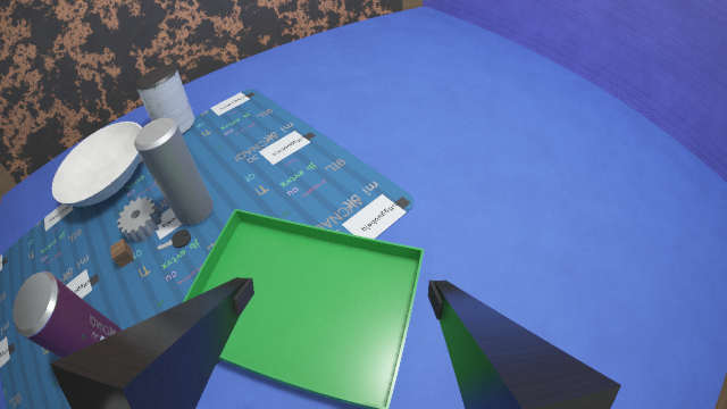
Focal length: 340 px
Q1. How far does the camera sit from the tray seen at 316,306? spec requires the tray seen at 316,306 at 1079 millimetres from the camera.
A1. Approximately 328 millimetres.

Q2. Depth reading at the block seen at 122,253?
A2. Close to 346 millimetres.

